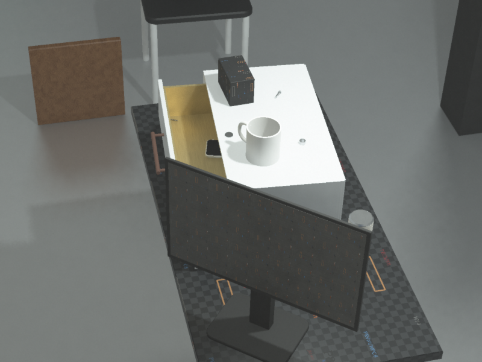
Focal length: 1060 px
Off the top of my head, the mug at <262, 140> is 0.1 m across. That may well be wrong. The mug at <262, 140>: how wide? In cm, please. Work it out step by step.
Distance from the camera ≈ 264.9 cm
Opposite edges: (244, 141), (280, 141)
Size in pixels = 280 − 244 = 36 px
Real size = distance from the camera × size in pixels / focal length = 264.9 × 36 / 1060 = 9.0 cm
